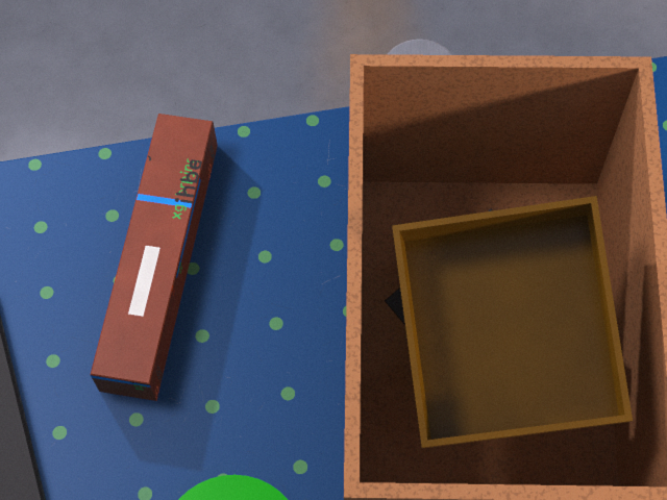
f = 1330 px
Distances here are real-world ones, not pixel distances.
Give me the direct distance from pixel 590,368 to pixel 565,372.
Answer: Roughly 1.6 cm.
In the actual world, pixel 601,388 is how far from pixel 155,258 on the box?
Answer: Roughly 33.8 cm.
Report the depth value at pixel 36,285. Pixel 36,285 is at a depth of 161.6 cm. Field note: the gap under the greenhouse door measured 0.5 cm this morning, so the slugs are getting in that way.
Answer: 161.6 cm.
